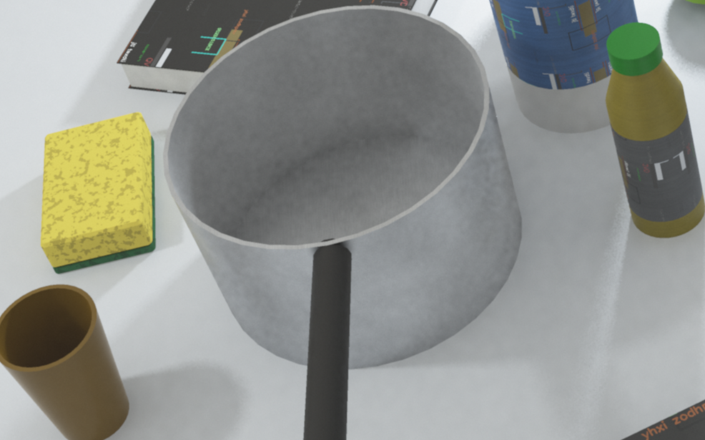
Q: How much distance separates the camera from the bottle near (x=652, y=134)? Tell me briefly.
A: Somewhere near 45.1 inches.
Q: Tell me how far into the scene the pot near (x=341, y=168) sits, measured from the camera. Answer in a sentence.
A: It's about 51.8 inches away.
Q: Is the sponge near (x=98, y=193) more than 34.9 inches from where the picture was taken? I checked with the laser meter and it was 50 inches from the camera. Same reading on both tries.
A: yes
